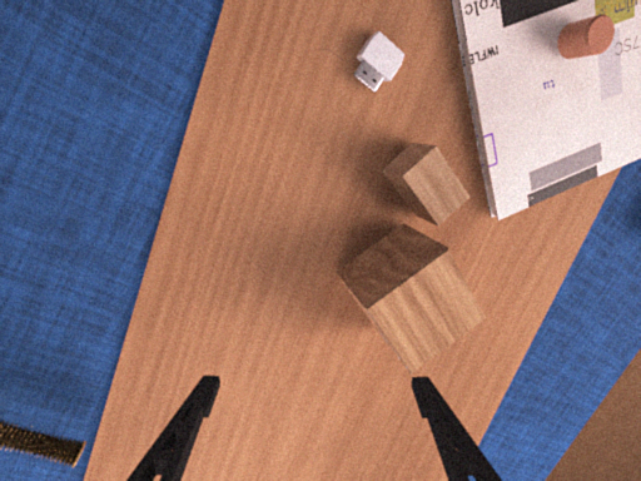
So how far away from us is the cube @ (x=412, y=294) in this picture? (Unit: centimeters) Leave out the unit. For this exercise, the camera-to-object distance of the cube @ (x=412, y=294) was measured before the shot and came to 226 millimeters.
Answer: 22.6
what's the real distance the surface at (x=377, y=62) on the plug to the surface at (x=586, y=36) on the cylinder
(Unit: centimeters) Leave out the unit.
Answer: 12.8
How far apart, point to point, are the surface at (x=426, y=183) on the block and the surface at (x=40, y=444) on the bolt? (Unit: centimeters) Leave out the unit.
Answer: 27.9
